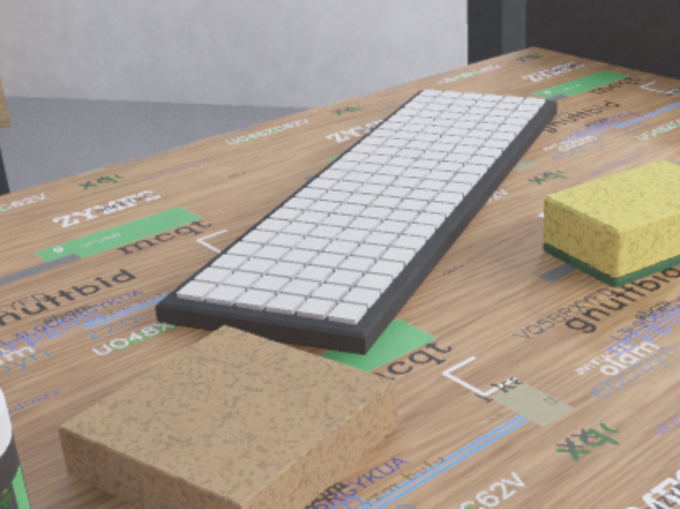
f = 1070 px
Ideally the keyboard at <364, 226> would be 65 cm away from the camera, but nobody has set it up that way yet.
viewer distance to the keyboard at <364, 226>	70 cm
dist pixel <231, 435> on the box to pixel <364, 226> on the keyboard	25 cm
